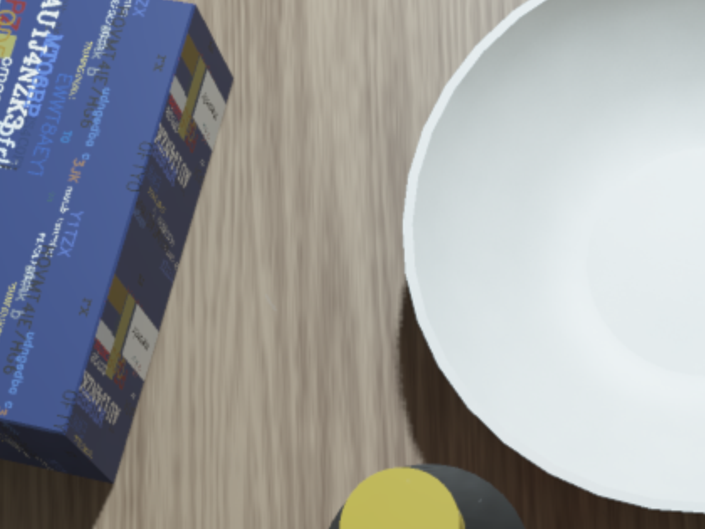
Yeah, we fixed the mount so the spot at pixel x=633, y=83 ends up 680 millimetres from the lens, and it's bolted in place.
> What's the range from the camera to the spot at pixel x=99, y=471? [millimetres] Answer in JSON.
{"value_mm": 662}
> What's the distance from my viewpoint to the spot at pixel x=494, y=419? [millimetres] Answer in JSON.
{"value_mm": 625}
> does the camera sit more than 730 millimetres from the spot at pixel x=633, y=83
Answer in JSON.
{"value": false}
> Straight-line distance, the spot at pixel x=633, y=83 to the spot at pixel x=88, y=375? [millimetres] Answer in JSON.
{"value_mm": 175}
